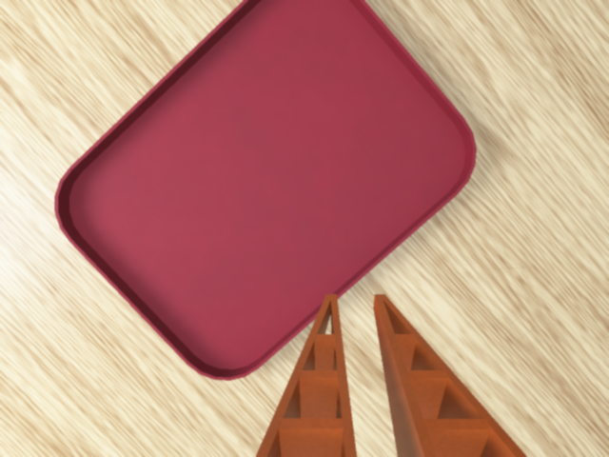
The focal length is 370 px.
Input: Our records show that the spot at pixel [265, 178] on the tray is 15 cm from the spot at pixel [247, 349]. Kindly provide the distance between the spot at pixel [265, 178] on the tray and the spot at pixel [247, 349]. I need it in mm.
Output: 150 mm
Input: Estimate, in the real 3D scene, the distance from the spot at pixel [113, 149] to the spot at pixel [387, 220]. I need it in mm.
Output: 238 mm
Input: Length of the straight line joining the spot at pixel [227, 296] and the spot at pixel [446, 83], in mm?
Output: 258 mm
